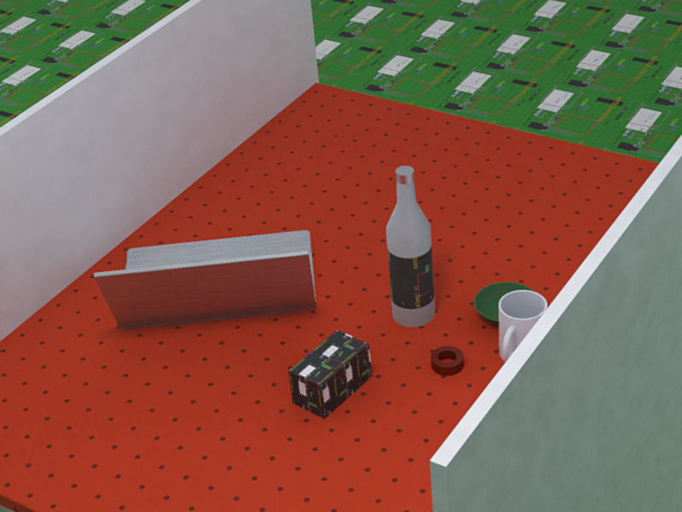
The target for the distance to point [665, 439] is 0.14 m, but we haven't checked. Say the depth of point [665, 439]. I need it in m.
It's 2.28 m away.
